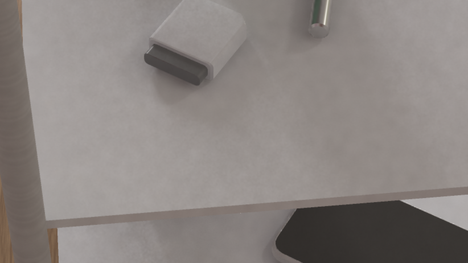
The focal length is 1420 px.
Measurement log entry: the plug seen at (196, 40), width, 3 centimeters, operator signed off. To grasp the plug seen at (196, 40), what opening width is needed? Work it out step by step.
Actual size = 3.0 cm (given)
There's nothing to calculate: the width is 3.0 cm.
